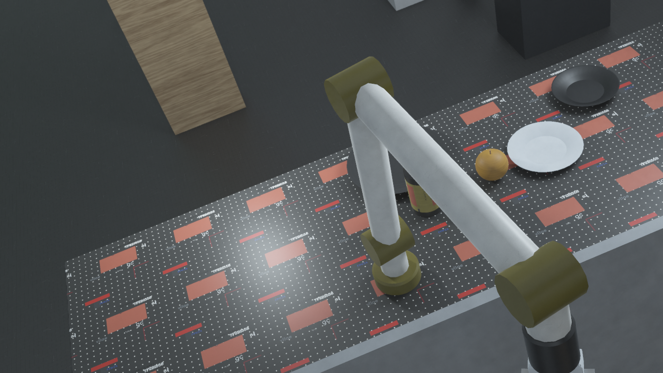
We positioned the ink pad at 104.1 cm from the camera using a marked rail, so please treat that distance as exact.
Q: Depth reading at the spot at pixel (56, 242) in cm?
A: 308.1
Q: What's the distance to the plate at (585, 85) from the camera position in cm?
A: 172.2
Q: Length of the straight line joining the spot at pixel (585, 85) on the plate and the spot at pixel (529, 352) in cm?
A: 97.6
